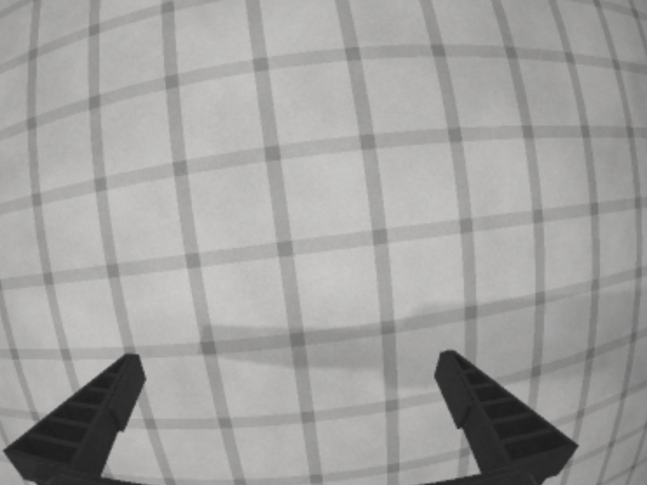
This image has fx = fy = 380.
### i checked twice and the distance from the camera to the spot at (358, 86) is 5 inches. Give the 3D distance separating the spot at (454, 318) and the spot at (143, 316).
4.7 inches

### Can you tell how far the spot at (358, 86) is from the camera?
5 inches

